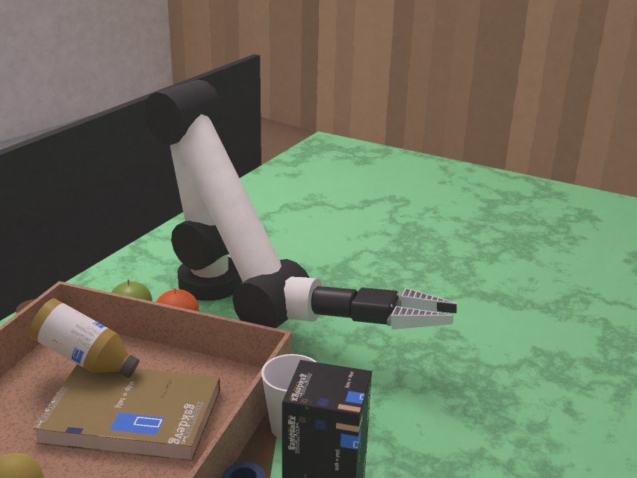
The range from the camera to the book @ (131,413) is 104.3 cm.
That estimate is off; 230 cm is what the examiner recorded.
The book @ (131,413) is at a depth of 230 cm.
